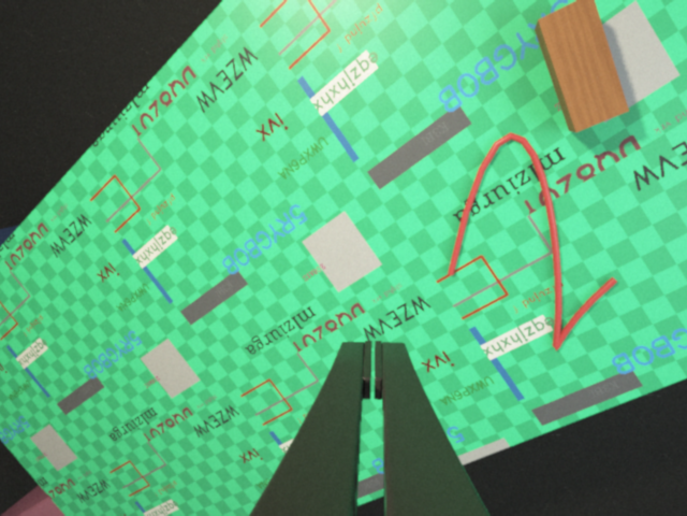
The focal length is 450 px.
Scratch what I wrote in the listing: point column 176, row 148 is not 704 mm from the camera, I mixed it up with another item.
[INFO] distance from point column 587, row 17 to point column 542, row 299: 249 mm
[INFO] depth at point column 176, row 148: 522 mm
